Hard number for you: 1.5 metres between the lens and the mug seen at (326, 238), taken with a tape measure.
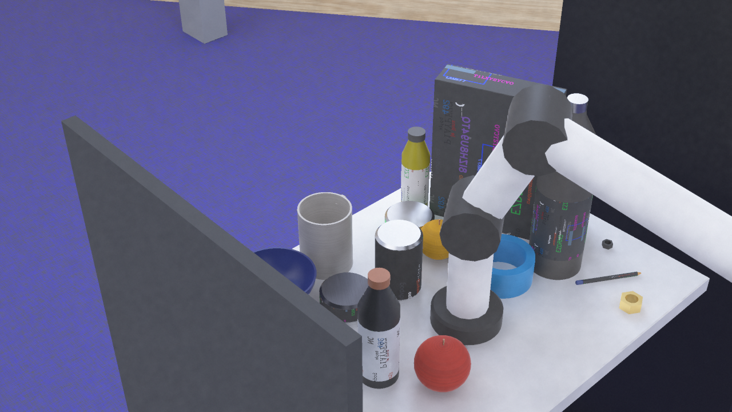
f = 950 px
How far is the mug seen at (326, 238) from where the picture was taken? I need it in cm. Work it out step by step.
Depth = 150.0 cm (your figure)
So the depth is 150.0 cm.
